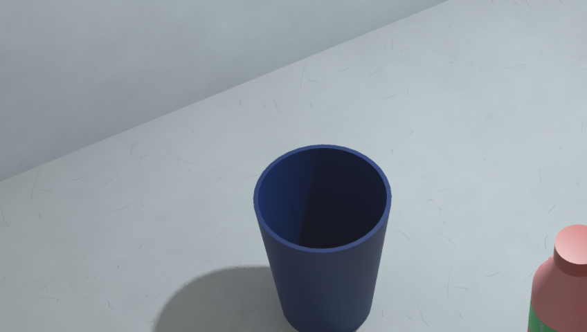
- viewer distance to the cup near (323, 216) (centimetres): 127
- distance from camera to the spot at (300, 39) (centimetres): 142
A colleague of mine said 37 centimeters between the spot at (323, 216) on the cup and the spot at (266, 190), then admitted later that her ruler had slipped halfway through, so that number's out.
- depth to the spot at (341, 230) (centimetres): 128
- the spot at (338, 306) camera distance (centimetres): 123
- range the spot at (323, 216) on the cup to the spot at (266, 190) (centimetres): 7
